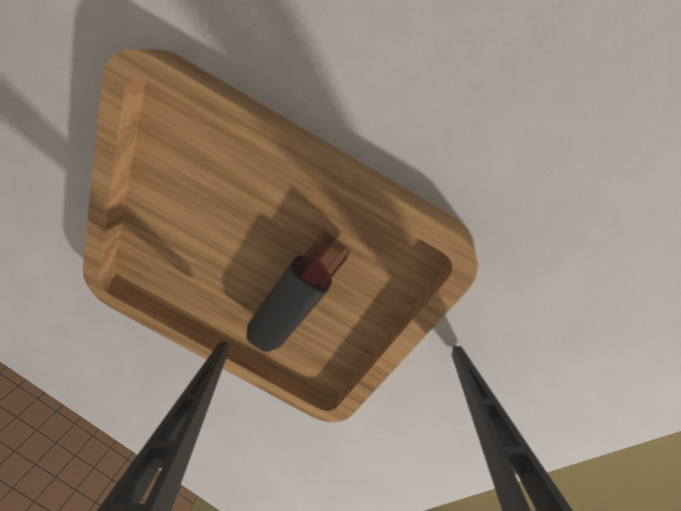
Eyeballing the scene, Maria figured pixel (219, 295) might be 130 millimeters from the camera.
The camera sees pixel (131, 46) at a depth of 115 millimeters.
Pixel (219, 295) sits 154 millimeters from the camera.
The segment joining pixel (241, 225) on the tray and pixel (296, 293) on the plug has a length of 33 millimeters.
